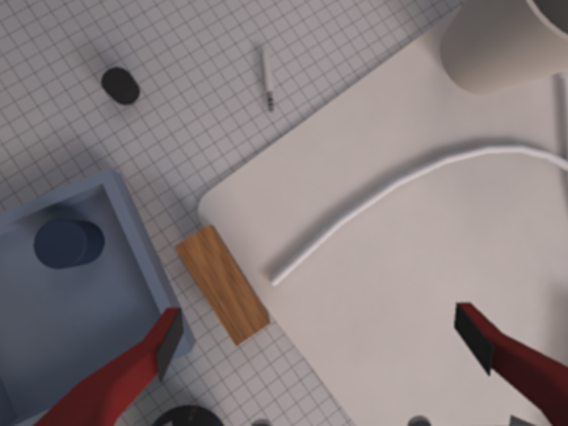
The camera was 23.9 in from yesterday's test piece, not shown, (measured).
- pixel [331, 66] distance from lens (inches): 10.9
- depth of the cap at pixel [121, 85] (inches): 9.7
